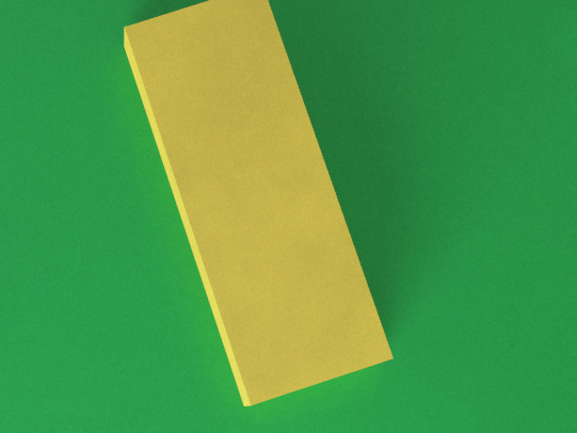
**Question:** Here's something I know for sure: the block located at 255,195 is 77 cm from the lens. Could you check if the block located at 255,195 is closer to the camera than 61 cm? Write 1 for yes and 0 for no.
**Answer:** 0

